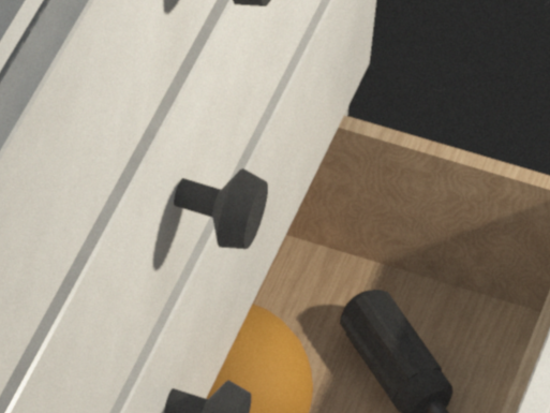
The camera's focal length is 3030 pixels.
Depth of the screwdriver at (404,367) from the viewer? Approximately 130.8 cm
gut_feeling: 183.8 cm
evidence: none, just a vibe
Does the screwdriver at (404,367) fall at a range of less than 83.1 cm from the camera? No
